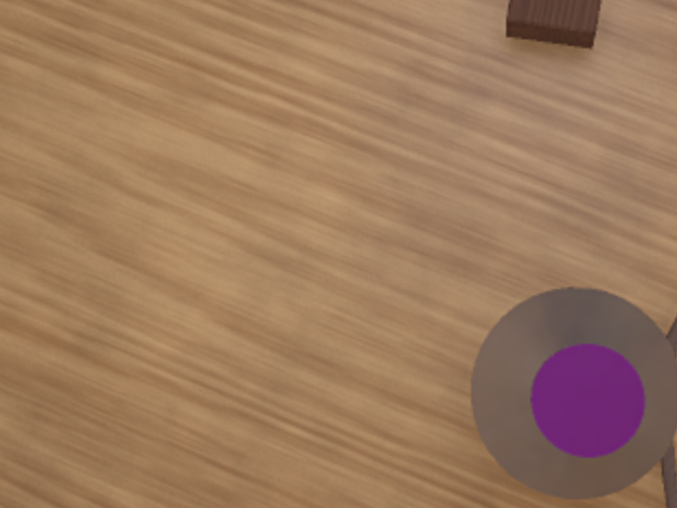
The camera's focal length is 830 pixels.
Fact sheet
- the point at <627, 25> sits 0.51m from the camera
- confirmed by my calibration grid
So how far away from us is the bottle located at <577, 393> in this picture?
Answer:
It's 0.289m away.
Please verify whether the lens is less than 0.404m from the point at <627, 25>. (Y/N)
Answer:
N.
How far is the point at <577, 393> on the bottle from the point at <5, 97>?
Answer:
I get 0.455m.
